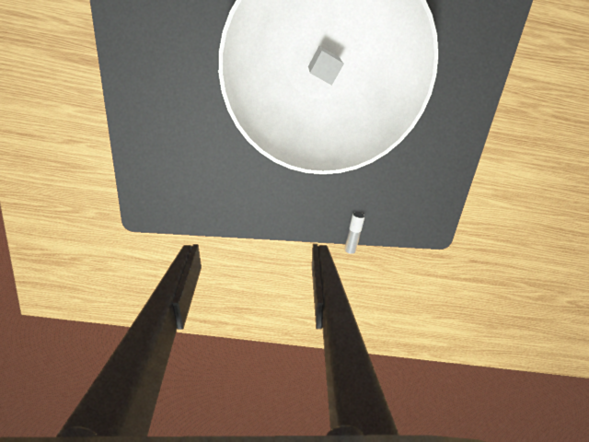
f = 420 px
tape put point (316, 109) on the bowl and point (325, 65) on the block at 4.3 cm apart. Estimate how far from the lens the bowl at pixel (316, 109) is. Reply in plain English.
The distance from the camera to the bowl at pixel (316, 109) is 32.6 cm.
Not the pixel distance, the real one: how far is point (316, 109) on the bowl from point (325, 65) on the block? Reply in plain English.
Between point (316, 109) on the bowl and point (325, 65) on the block, the distance is 4.3 cm.
